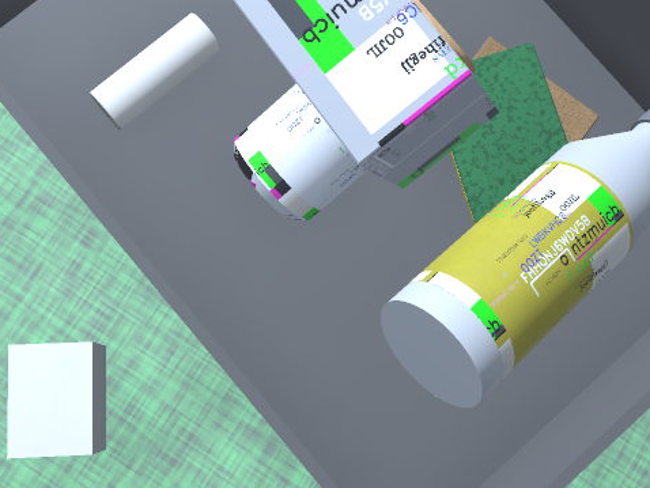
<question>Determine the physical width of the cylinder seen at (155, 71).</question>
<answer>Looks like 2.7 cm.</answer>
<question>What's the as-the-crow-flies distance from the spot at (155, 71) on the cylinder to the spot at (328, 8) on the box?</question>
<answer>It comes to 18.9 cm.</answer>
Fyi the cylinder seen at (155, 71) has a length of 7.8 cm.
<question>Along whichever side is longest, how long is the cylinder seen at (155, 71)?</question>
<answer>From what you told me, 7.8 cm.</answer>
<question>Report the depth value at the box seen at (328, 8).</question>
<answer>The camera is 51.1 cm from the box seen at (328, 8).</answer>
